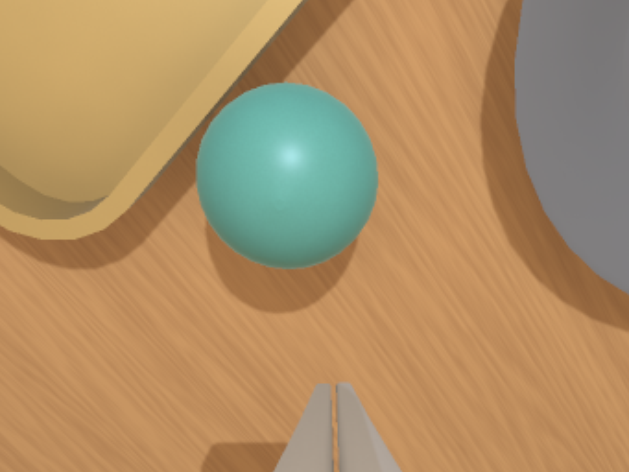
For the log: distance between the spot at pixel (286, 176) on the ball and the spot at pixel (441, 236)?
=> Approximately 85 millimetres.
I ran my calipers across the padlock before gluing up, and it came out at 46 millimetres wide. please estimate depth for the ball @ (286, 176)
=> I'd say 166 millimetres.
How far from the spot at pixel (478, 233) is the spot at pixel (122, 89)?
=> It comes to 136 millimetres.
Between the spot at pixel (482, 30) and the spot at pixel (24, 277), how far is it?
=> Approximately 192 millimetres.
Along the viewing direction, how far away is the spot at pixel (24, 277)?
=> 242 millimetres from the camera.
